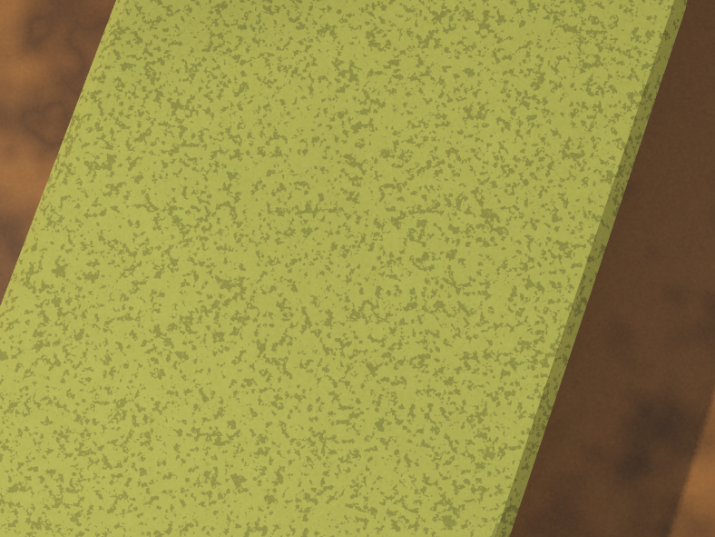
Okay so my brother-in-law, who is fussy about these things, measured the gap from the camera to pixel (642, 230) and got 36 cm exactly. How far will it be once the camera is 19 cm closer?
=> 17 cm
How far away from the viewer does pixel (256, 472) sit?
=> 30 cm
